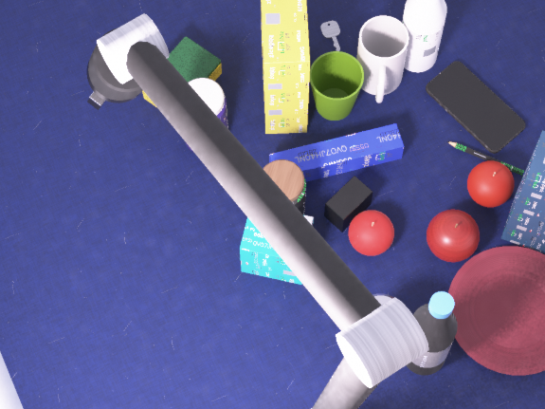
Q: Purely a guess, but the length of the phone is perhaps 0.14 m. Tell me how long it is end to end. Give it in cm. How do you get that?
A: Depth ≈ 202.3 cm
Edge pixels: (439, 73), (511, 140)
Apparent size = √((511 − 439)² + (140 − 73)²) = 98 px
Focal length ≈ 1360 px
Physical size = depth × apparent size ÷ focal length = 202.3 × 98 ÷ 1360 = 14.6 cm
